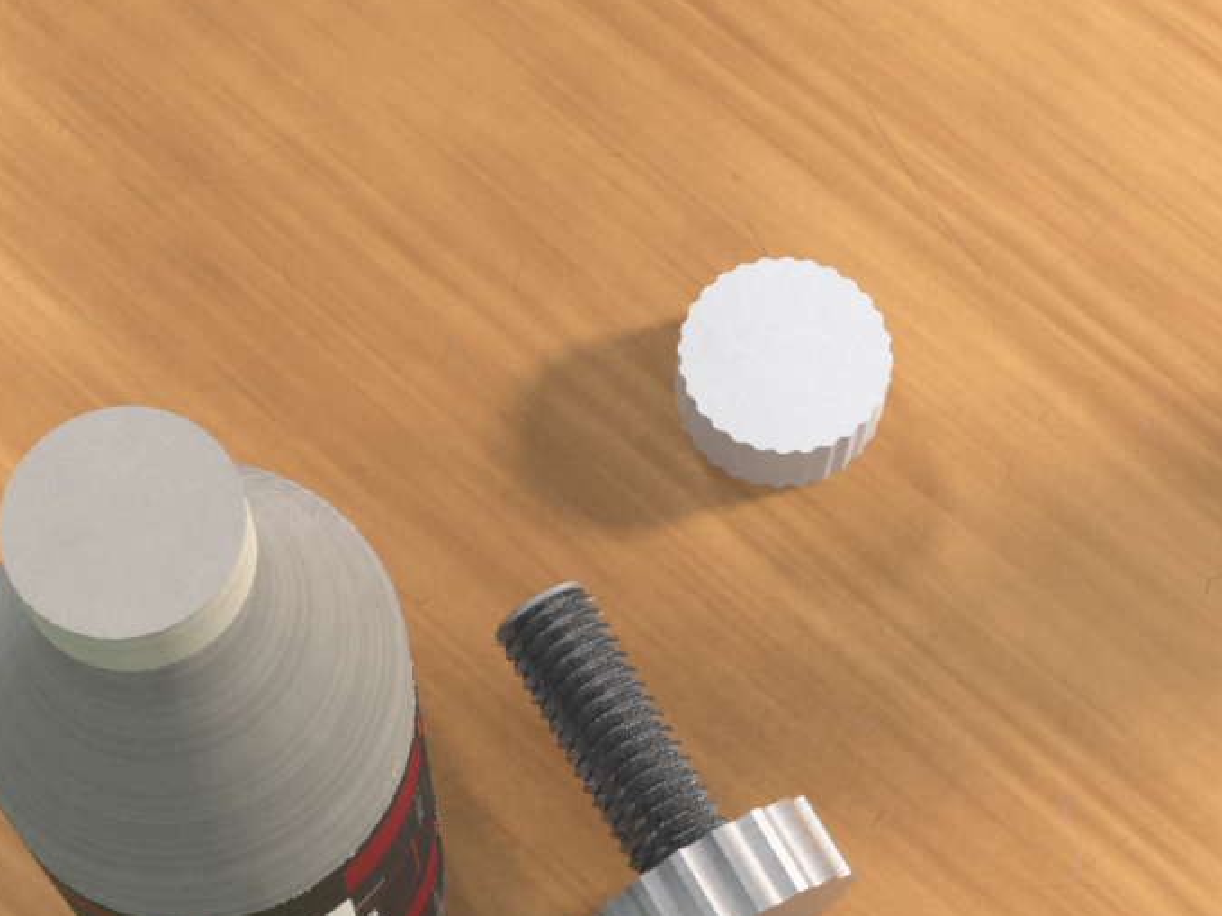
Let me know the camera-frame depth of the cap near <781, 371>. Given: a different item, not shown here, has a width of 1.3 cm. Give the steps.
True size ≈ 4.1 cm
Edges: (676, 361), (888, 383)
Apparent size = sqrt((888 - 676)^2 + (383 - 361)^2) = 213 px
Focal length ≈ 2800 px
Distance = focal length * true size / apparent size = 2800 * 4.1 / 213 = 53.9 cm
